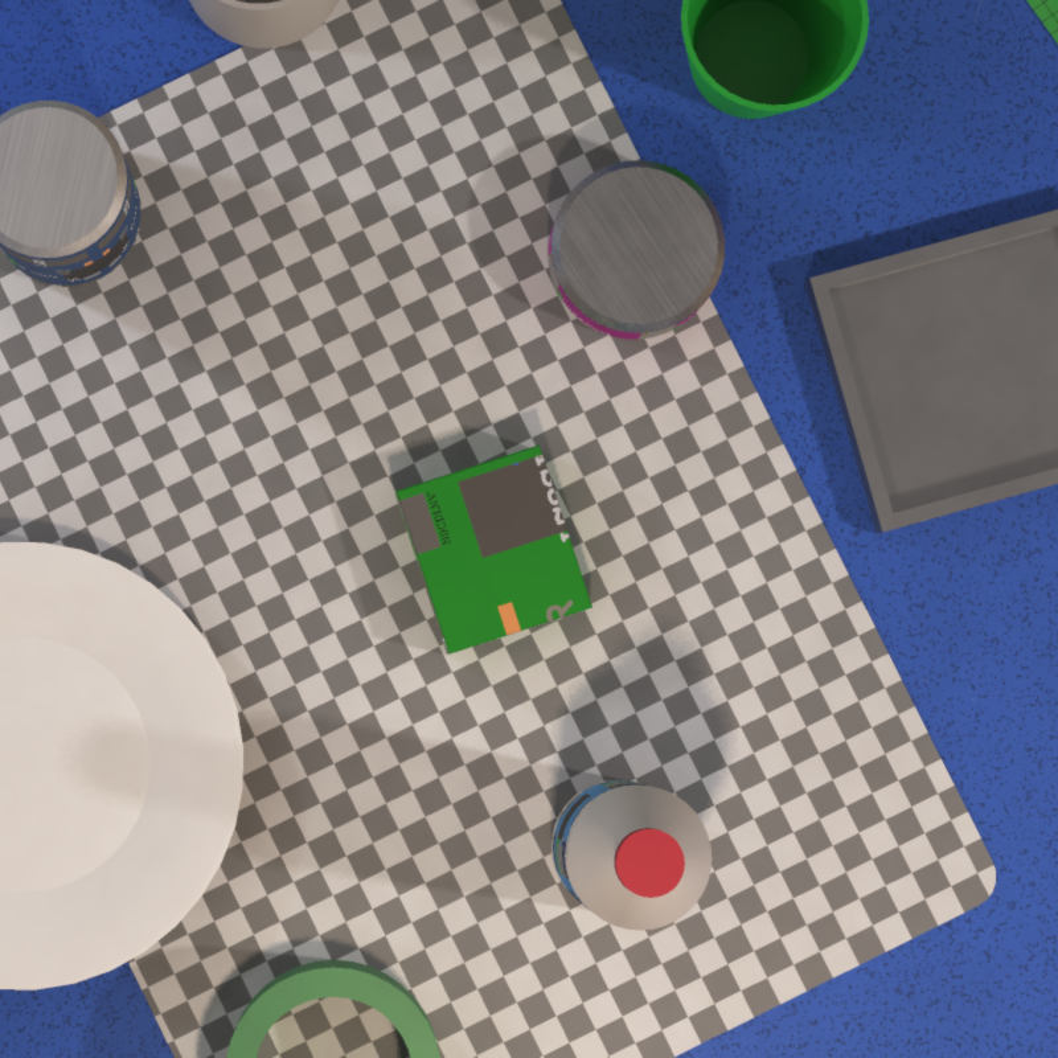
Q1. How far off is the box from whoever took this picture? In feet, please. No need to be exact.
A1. The camera is 5 feet from the box.

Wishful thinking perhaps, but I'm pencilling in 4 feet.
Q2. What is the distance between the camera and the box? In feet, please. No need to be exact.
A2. Roughly 5 feet.

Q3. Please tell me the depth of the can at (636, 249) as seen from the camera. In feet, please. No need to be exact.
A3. Close to 5 feet.

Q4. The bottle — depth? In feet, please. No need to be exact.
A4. Depth: 5 feet.

